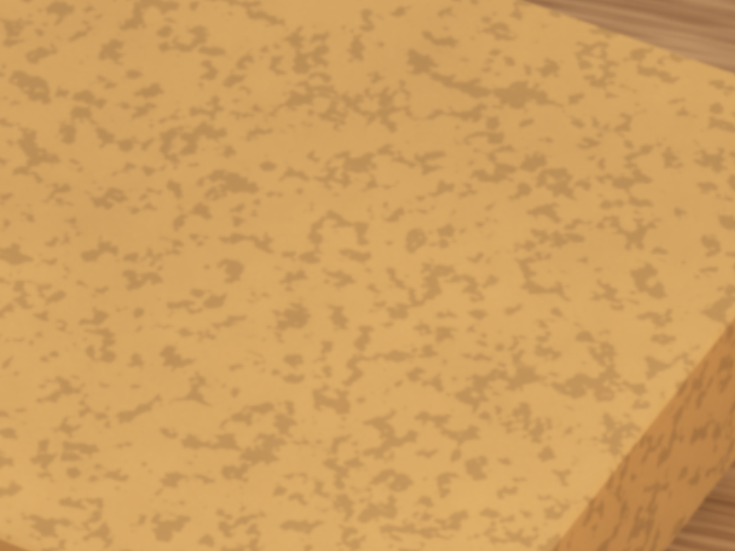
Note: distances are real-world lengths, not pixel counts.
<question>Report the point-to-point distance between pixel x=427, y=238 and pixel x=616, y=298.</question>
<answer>Approximately 3 cm</answer>
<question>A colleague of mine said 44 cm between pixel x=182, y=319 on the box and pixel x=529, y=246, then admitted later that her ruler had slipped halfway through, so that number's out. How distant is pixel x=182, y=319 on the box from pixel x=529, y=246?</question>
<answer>Approximately 6 cm</answer>
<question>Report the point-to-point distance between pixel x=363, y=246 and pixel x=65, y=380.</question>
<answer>Approximately 6 cm</answer>
